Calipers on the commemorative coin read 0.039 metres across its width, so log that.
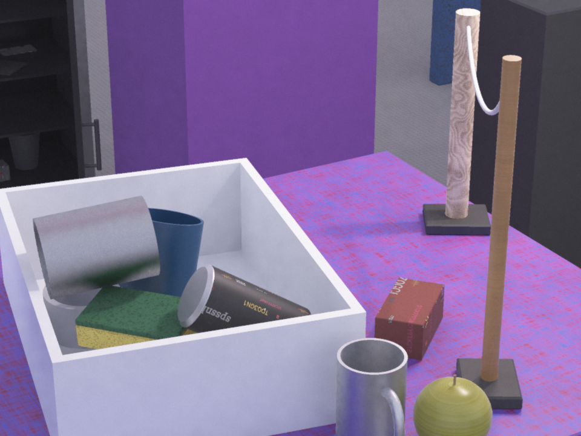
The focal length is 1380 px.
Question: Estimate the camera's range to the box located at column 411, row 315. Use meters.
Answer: 1.5 metres

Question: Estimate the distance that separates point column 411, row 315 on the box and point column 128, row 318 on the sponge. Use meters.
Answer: 0.3 metres

